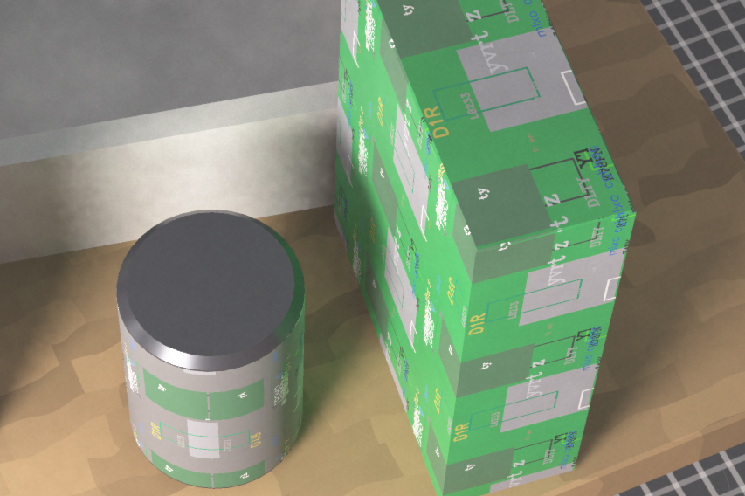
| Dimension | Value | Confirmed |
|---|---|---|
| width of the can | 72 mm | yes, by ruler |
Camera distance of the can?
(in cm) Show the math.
True size = 7.2 cm (your figure)
Endpoints: (122, 349), (303, 349)
Size in pixels = 303 − 122 = 181 px
Focal length ≈ 2390 px
Distance = focal length × true size / size in pixels = 2390 × 7.2 / 181 = 95.1 cm
